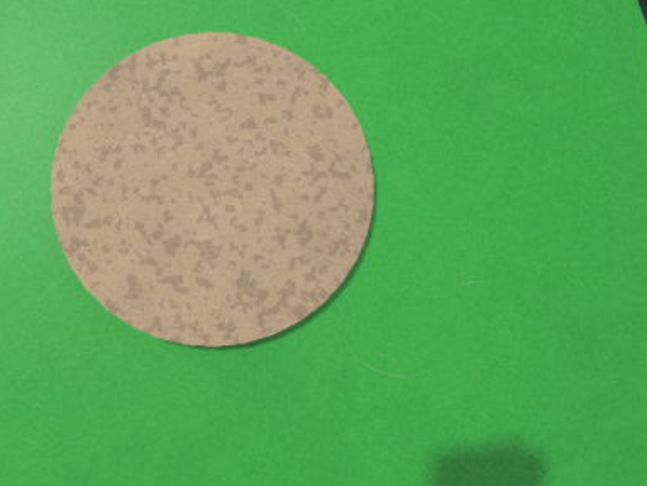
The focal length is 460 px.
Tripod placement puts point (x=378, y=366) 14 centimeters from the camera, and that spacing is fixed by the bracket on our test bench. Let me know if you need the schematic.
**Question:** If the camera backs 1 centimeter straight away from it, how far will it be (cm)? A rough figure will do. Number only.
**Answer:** 15

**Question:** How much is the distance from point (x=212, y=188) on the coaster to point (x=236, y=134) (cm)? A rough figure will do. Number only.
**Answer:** 2

